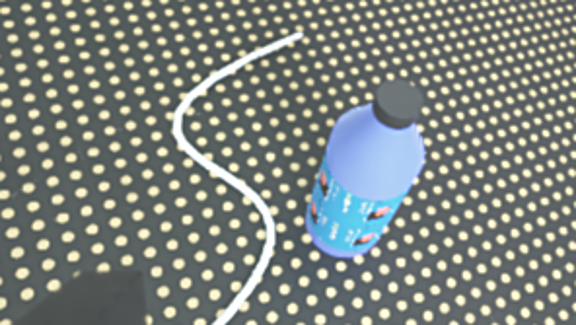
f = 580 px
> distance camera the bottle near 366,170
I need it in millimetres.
382 mm
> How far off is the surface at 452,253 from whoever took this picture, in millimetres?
511 mm
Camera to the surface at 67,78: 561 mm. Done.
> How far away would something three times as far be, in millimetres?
1683 mm
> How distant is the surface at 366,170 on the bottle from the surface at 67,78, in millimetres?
310 mm
